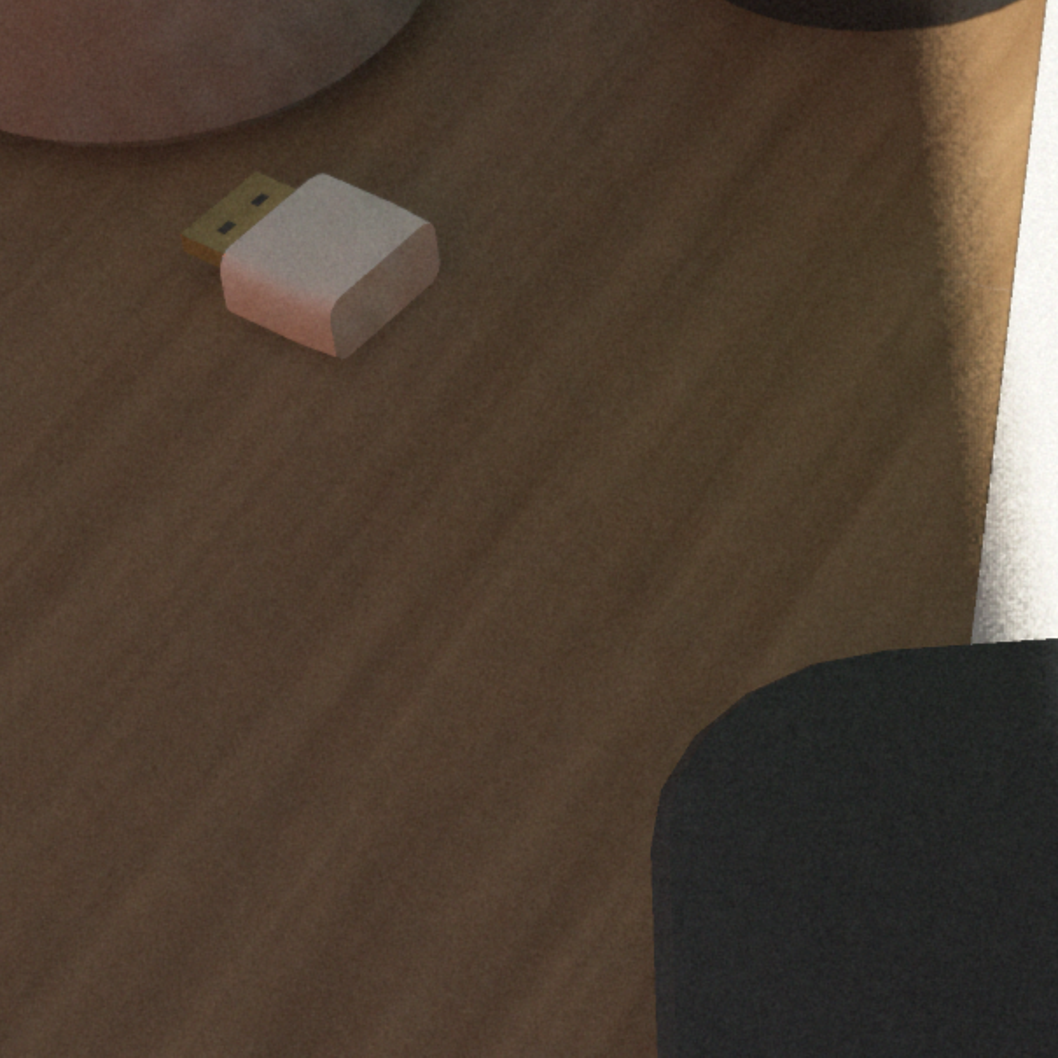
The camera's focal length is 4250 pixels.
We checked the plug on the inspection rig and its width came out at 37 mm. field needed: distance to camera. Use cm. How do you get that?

Real size ≈ 3.7 cm (as stated)
Endpoints: (208, 209), (408, 302)
Size in the image = √((408 − 208)² + (302 − 209)²) = 221 px
Distance = focal length × real size / size in the image = 4250 × 3.7 / 221 = 71.2 cm
